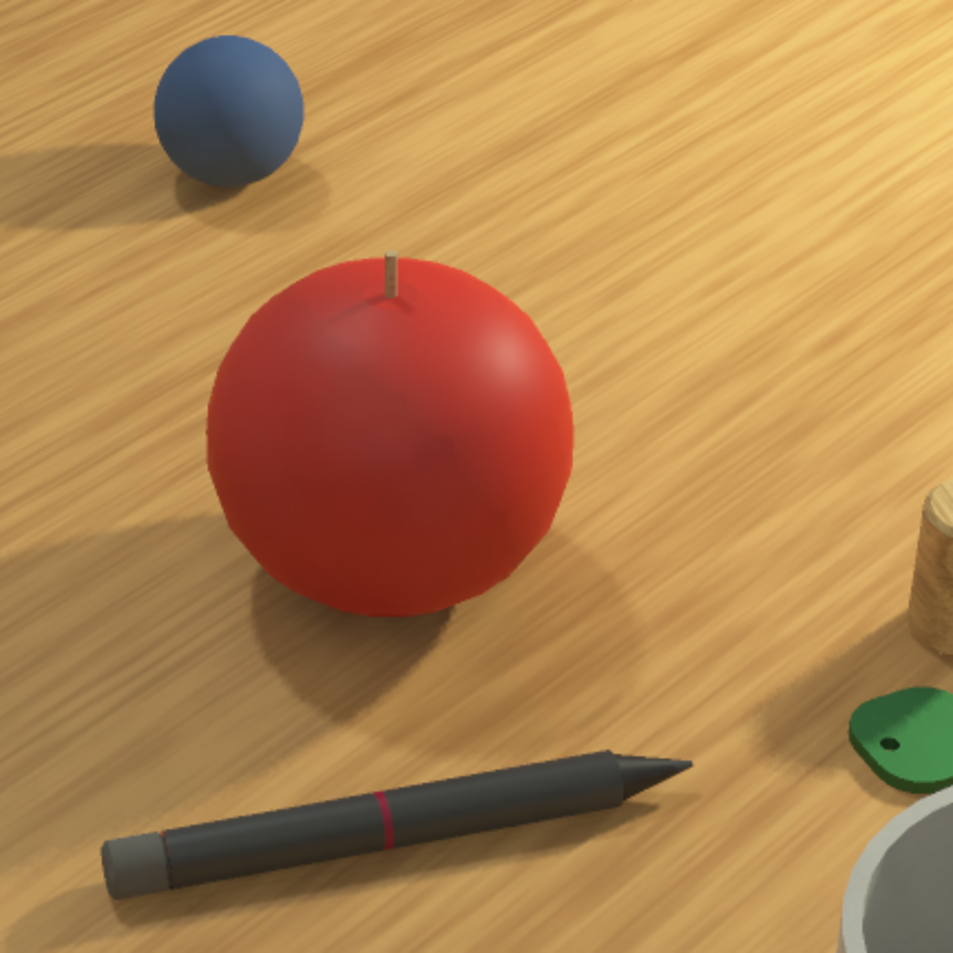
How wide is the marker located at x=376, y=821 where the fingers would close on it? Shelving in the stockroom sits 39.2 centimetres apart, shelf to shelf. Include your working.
Distance from the camera ≈ 56.0 cm
Edges: (392, 790), (402, 846)
Size in pixels = √((402 - 392)² + (846 - 790)²) = 57 px
Focal length ≈ 2880 px
Real size = distance from the camera · size in pixels / focal length = 56.0 · 57 / 2880 = 1.1 cm
